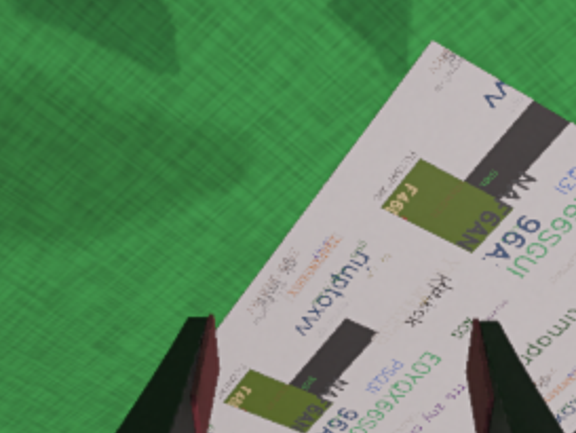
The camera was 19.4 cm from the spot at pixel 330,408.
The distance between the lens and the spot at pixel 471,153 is 14.4 cm.
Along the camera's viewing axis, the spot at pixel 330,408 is 19.4 cm out.
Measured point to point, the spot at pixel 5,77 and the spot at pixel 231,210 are 5 cm apart.
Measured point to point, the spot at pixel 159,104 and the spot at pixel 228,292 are 4.9 cm apart.
